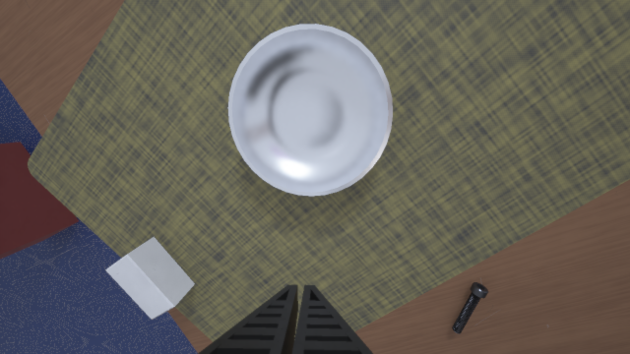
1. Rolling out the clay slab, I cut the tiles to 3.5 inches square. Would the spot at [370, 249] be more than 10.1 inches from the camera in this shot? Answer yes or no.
no
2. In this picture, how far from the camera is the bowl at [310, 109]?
7.5 inches
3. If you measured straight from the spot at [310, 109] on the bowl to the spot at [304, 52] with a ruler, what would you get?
1.6 inches
